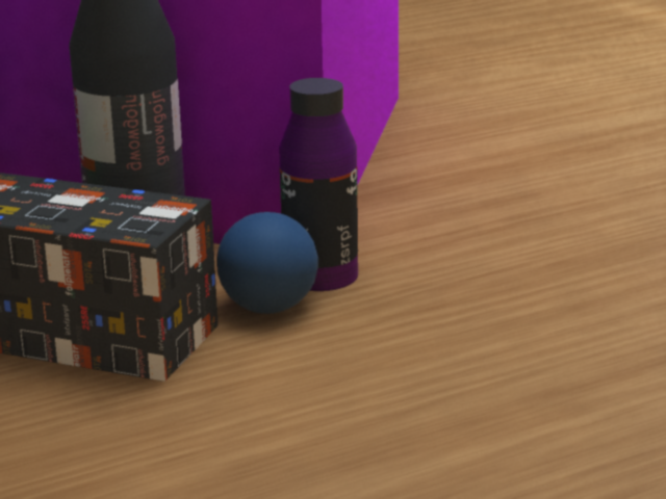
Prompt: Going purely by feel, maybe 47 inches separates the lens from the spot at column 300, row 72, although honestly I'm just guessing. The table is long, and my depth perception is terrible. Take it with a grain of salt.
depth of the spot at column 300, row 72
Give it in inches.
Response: It's 34.1 inches away.

